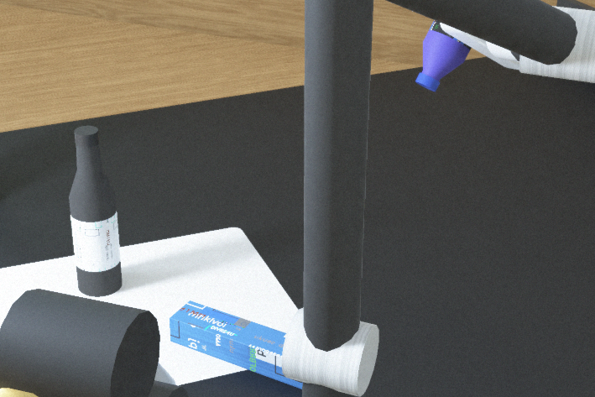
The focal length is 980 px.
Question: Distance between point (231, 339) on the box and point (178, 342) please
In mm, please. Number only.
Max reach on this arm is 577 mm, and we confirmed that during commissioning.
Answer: 85

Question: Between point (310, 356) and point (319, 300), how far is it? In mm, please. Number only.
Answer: 68

